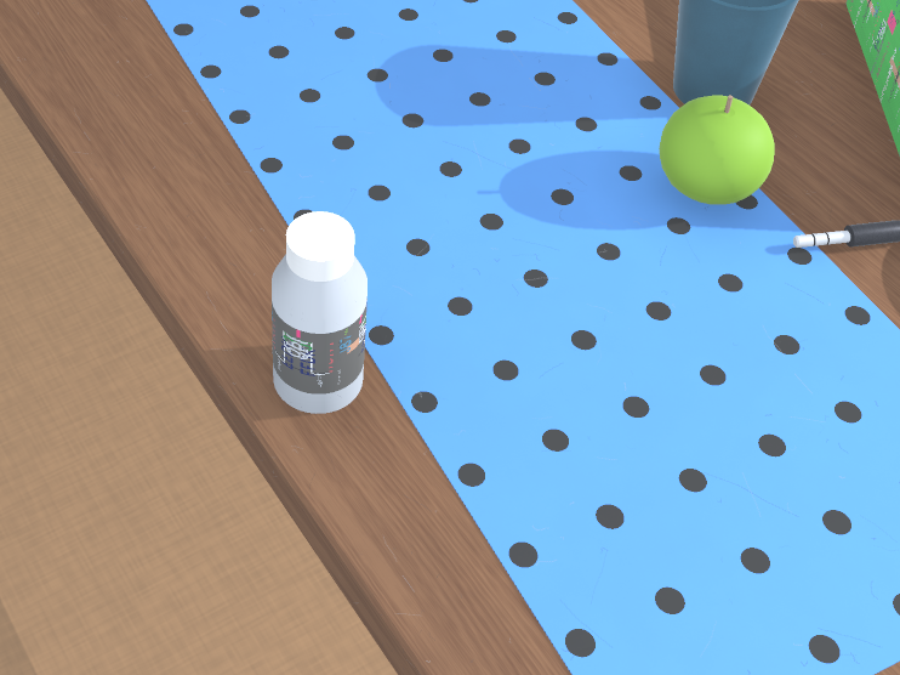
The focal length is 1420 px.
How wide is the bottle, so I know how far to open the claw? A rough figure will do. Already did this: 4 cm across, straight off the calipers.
4 cm

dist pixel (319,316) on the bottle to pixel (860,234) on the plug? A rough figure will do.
30 cm

